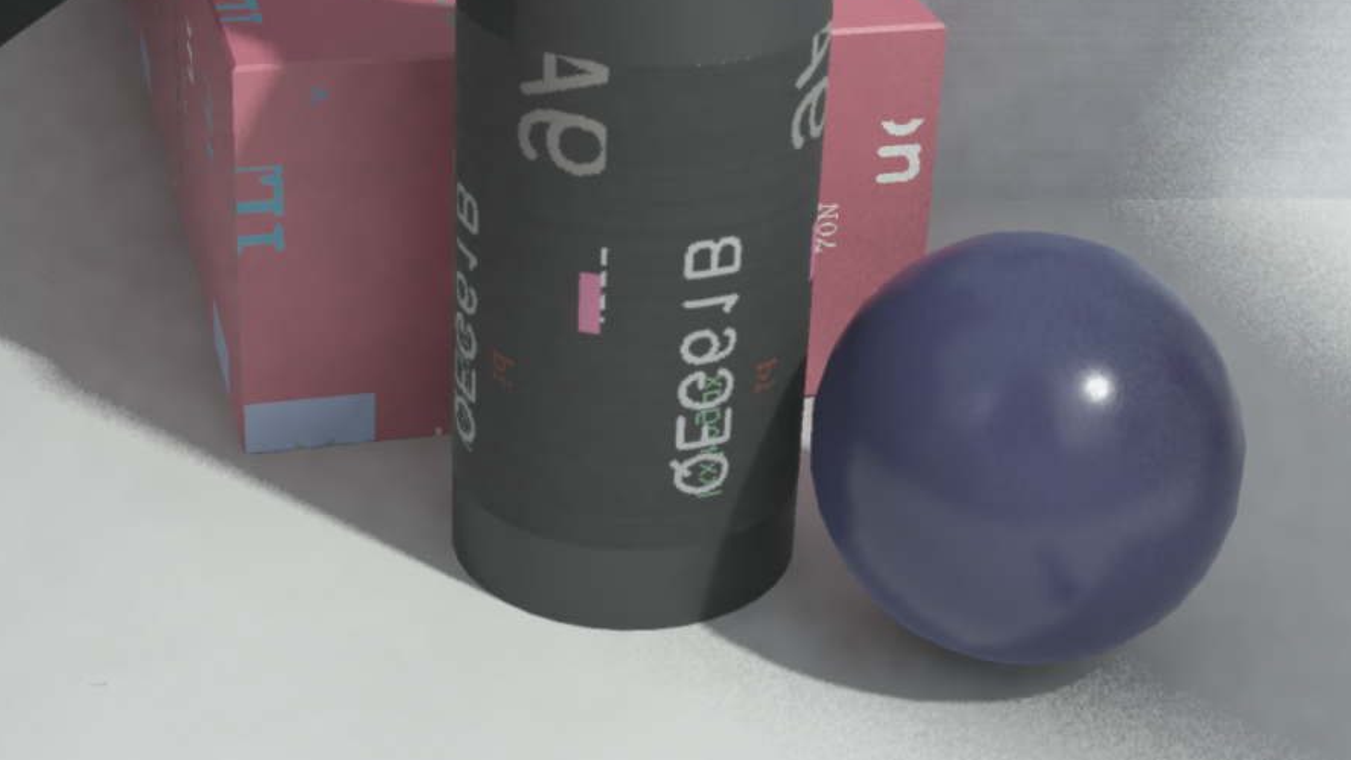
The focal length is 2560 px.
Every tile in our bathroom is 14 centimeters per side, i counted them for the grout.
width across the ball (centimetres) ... 6.5
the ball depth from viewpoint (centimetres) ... 36.4
